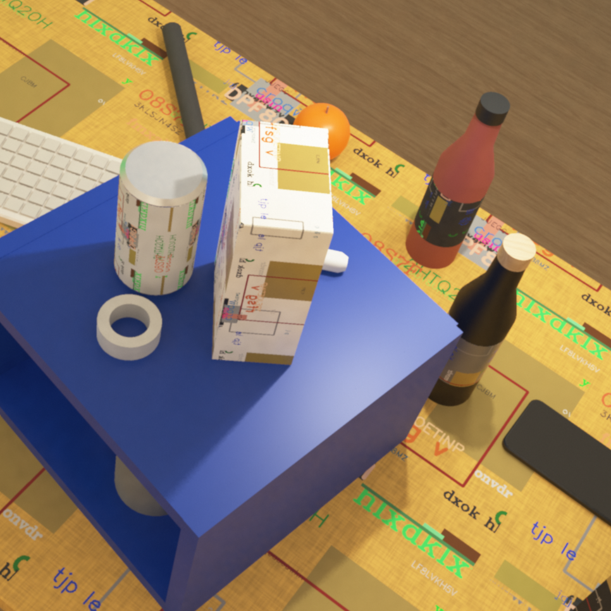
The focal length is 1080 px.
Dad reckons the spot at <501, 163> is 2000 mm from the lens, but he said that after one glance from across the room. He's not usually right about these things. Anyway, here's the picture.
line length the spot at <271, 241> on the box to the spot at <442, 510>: 416 mm.
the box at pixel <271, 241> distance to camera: 744 mm.
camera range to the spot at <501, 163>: 2509 mm.
